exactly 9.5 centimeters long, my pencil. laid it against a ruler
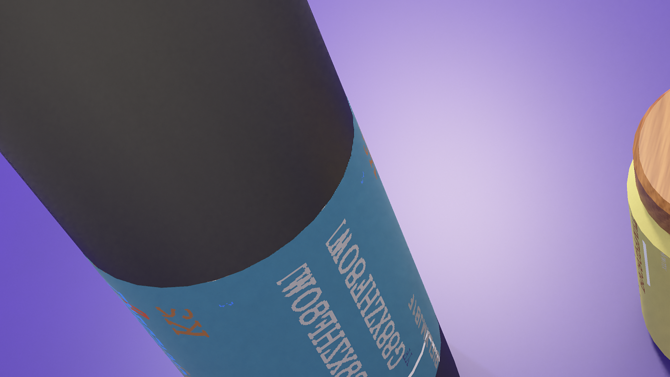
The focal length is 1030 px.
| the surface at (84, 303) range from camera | 48.8 centimeters |
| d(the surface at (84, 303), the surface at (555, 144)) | 23.1 centimeters |
